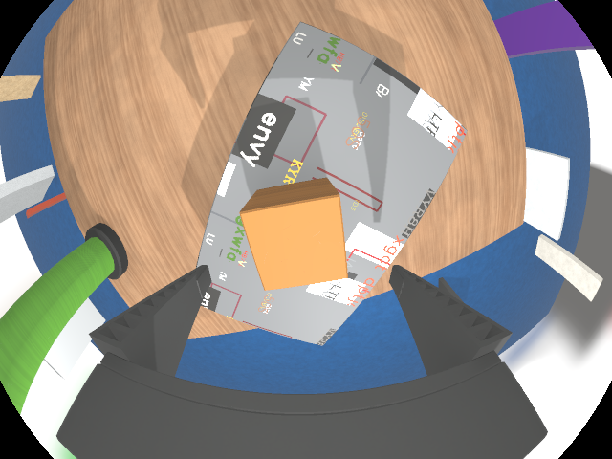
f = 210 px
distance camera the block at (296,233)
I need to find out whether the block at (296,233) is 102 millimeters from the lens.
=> 86 millimeters
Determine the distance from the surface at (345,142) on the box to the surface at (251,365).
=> 2332 millimeters
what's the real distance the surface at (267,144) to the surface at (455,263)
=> 1800 millimeters
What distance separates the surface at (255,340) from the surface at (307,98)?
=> 1917 millimeters
